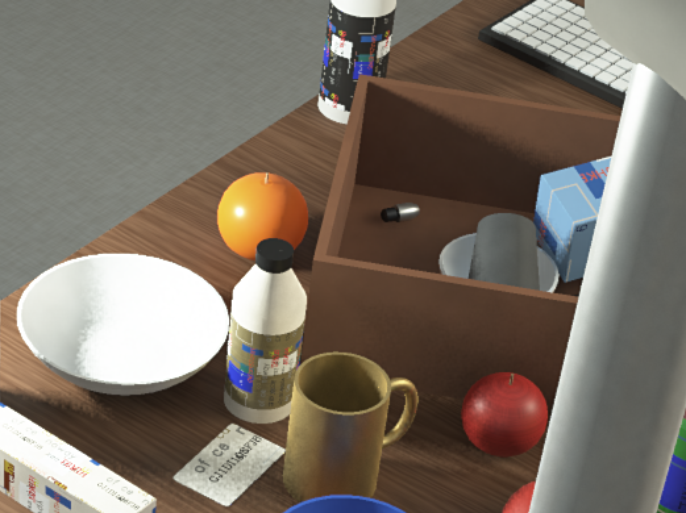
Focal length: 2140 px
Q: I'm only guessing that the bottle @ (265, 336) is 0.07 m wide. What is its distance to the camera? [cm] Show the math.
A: Physical span ≈ 5.7 cm
Endpoints: (231, 327), (302, 334)
Span in pixels = √((302 - 231)² + (334 - 327)²) = 71 px
Distance = focal length × physical span / span in pixels = 2140 × 5.7 / 71 = 171.8 cm
